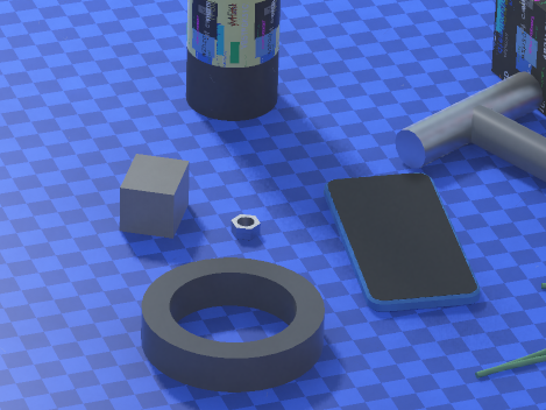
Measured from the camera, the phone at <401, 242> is 2.63 m away.
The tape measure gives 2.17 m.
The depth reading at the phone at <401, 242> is 2.17 m.
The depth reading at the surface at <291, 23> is 2.37 m.
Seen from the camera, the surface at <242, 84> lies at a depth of 2.27 m.
